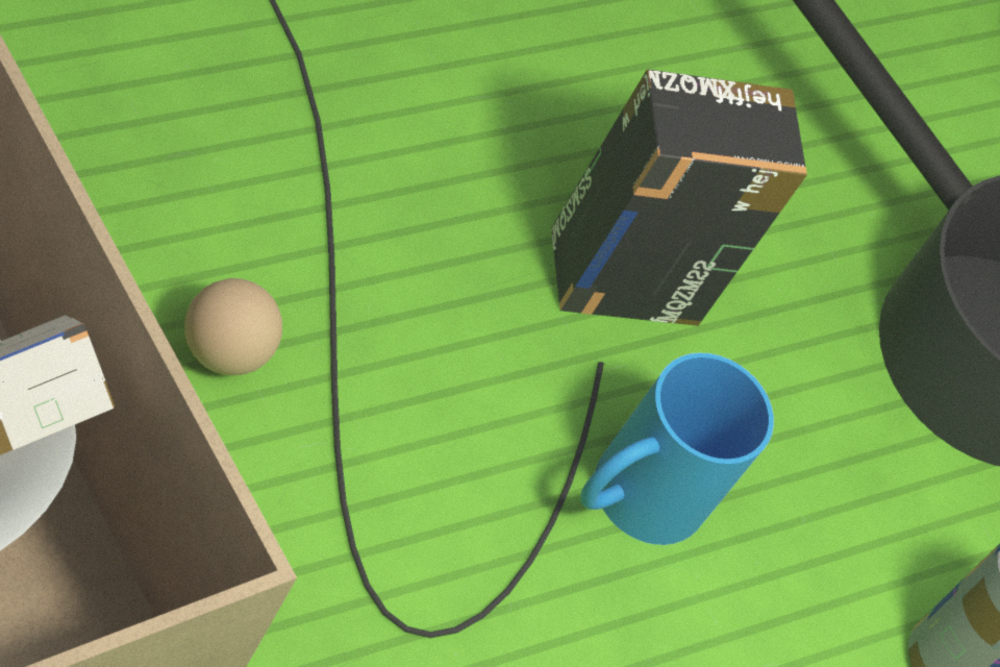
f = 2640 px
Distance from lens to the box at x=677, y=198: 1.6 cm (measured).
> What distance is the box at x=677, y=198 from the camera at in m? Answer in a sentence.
I think there's been a mix-up: it looks like 1.56m, not 1.6 cm.
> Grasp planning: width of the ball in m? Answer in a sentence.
I'd put it at 0.06m.
